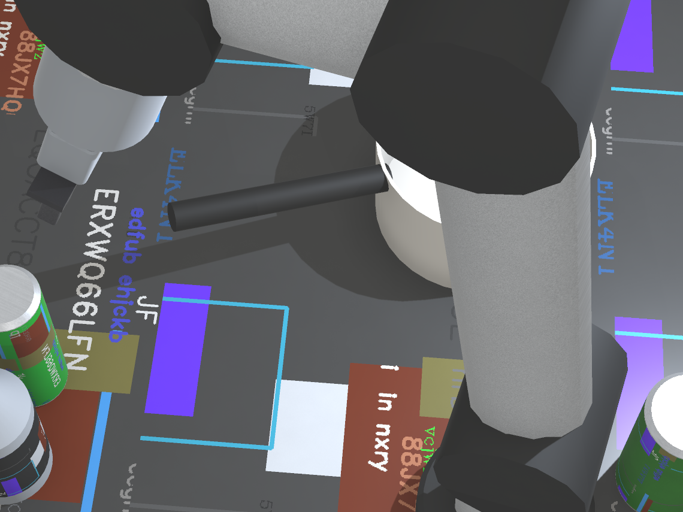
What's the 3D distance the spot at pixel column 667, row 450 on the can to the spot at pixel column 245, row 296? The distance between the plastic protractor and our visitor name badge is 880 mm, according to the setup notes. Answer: 363 mm
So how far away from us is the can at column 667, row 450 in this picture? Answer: 983 mm
